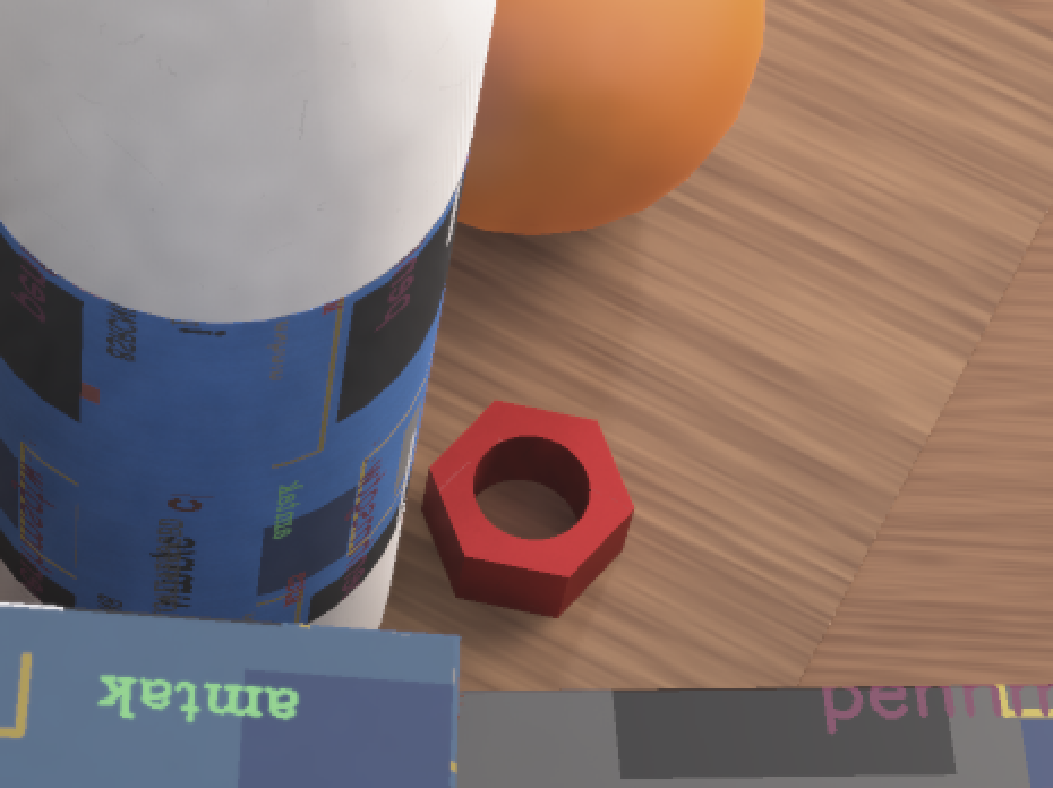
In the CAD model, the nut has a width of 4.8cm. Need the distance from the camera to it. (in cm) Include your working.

True size = 4.8 cm (your figure)
Endpoints: (427, 489), (629, 529)
Size in the image = √((629 − 427)² + (529 − 489)²) = 206 px
Focal length ≈ 3950 px
Distance = focal length × true size / size in the image = 3950 × 4.8 / 206 = 92.0 cm
